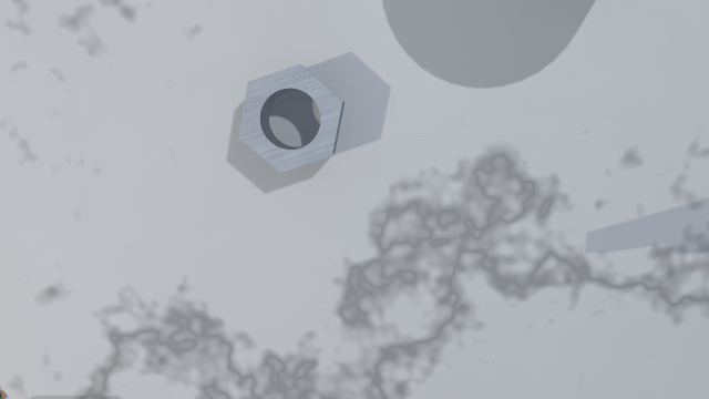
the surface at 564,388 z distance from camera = 25.5 centimeters
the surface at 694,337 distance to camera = 25 centimeters
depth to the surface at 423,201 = 24.4 centimeters
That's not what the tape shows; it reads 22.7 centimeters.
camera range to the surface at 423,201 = 22.7 centimeters
